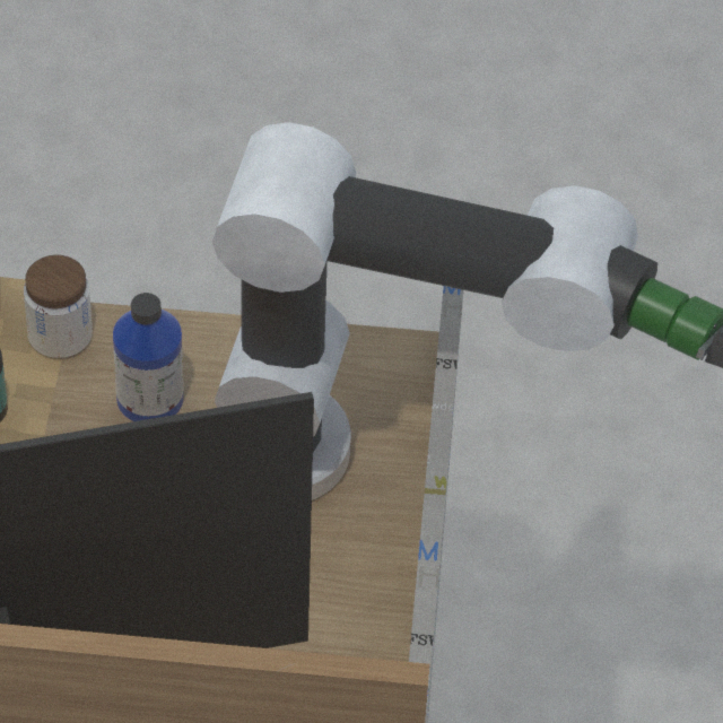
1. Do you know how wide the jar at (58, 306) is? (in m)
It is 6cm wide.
0.06
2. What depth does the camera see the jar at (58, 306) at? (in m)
2.9
